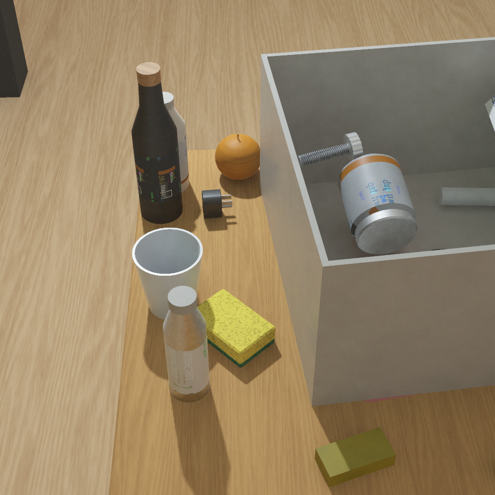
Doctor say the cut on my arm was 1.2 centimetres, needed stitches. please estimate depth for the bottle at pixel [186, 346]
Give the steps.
True span ≈ 4.5 cm
Edges: (165, 345), (207, 342)
Apparent span = √((207 - 165)² + (345 - 342)²) = 42 px
Focal length ≈ 840 px
Depth = focal length · true span / apparent span = 840 · 4.5 / 42 = 90.0 cm
